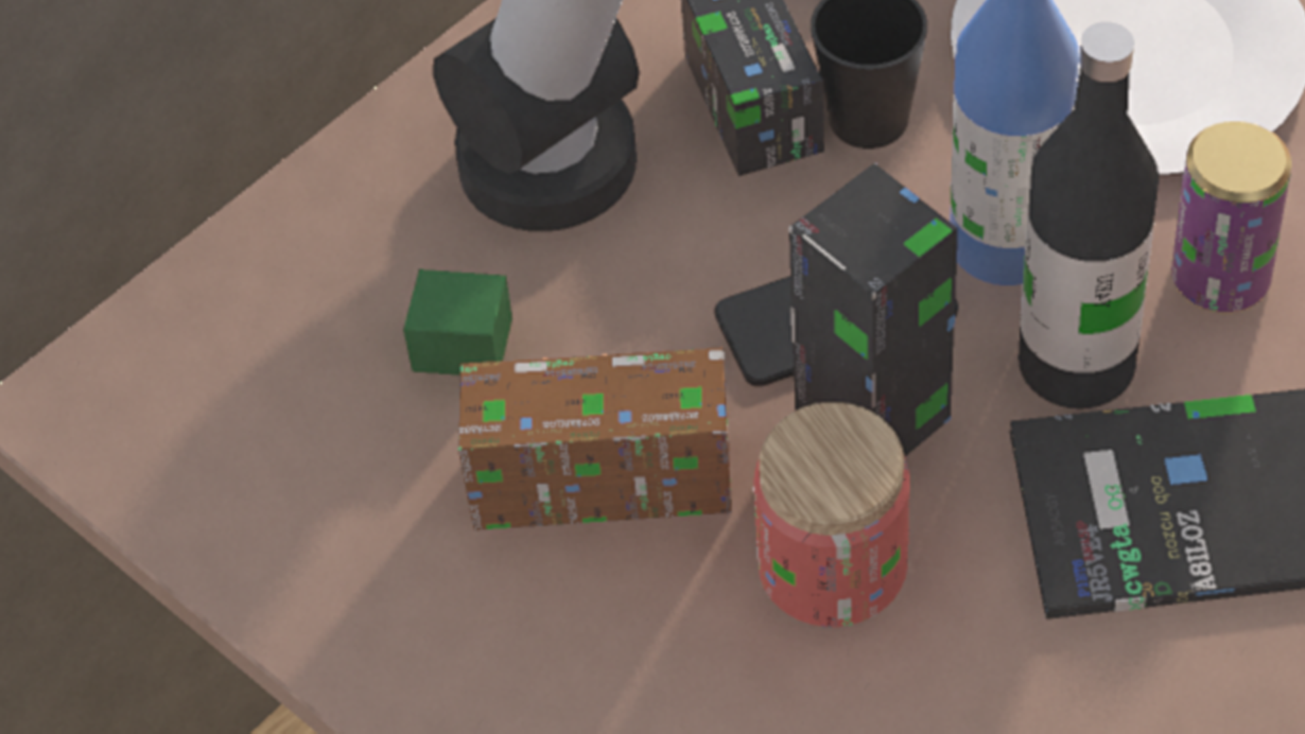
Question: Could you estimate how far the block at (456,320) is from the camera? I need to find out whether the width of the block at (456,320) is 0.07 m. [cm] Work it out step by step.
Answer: True size ≈ 6.4 cm
Edge pixels: (406, 319), (509, 327)
Size in the image = √((509 − 406)² + (327 − 319)²) = 103 px
Focal length ≈ 2710 px
Depth = focal length × true size / size in the image = 2710 × 6.4 / 103 = 168.4 cm
